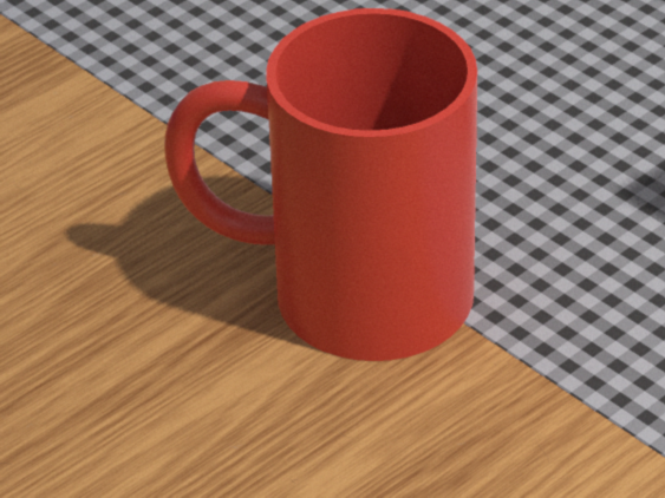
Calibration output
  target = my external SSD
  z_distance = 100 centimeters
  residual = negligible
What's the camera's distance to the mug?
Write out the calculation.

Actual size ≈ 10.2 cm
Opposite edges: (173, 184), (475, 184)
Apparent size = 475 − 173 = 302 px
Focal length ≈ 2570 px
Distance from the camera = focal length × actual size ÷ apparent size = 2570 × 10.2 ÷ 302 = 86.8 cm
